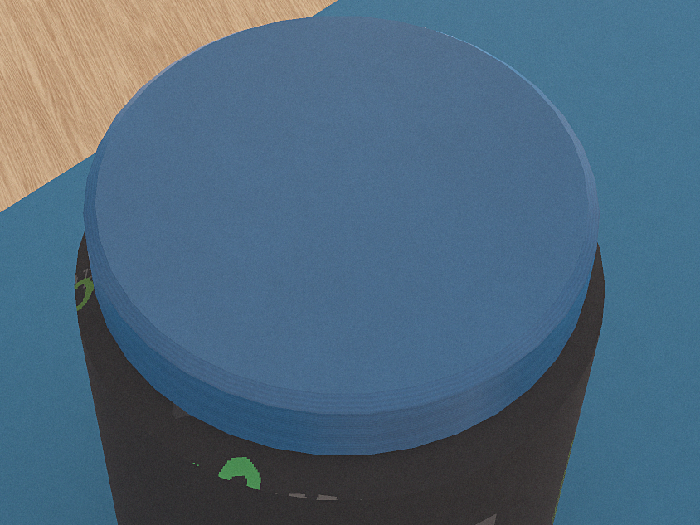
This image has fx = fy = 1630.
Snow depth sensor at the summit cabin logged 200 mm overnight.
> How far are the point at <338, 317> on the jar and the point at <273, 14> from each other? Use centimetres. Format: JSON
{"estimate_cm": 260.5}
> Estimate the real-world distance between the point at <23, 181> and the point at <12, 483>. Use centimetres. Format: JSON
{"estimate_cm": 226.7}
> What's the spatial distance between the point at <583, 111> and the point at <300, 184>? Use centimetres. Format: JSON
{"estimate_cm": 17.9}
